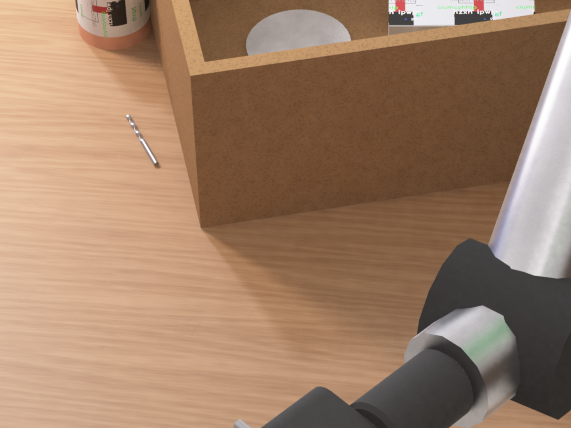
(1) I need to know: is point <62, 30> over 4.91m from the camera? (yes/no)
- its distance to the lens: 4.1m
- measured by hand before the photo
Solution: no
